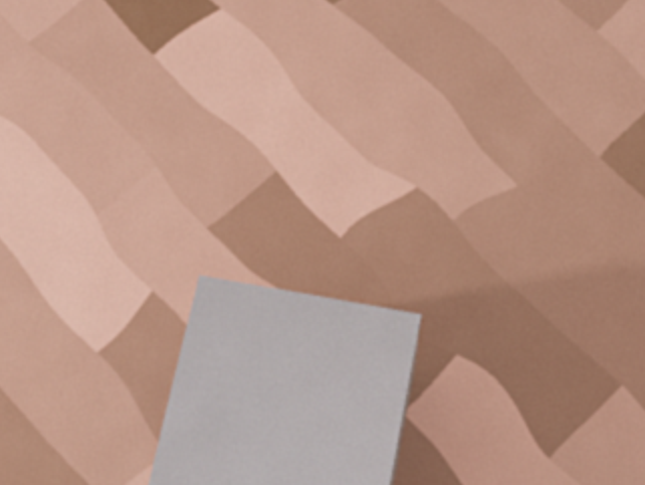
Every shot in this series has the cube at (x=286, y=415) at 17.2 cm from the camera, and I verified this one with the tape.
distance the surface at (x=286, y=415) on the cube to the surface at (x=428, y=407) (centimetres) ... 4.4
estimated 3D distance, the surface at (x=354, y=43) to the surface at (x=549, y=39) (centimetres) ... 4
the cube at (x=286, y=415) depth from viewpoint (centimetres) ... 17.2
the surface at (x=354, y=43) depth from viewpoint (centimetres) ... 23.5
